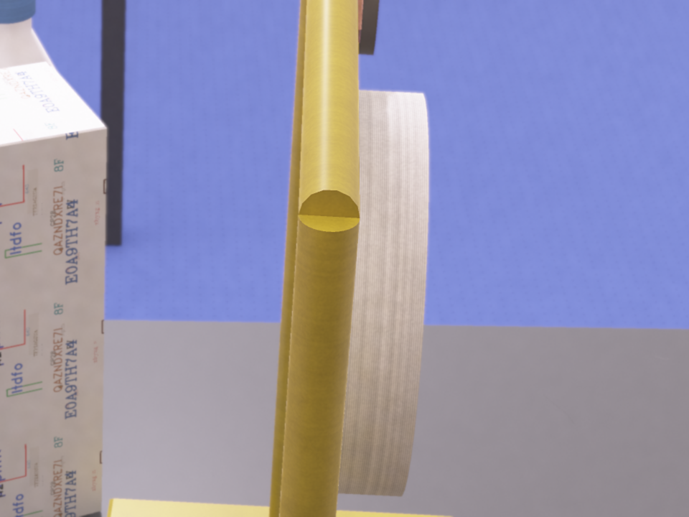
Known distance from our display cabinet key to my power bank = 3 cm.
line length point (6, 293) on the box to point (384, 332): 46 cm
